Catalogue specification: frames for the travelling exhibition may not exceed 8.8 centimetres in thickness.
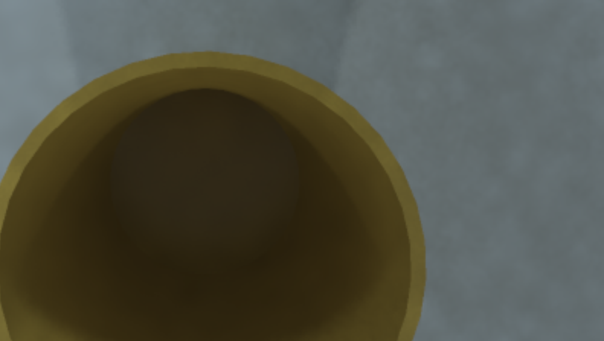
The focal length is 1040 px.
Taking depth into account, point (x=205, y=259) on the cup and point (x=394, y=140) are 7 centimetres apart.
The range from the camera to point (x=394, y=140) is 31 centimetres.
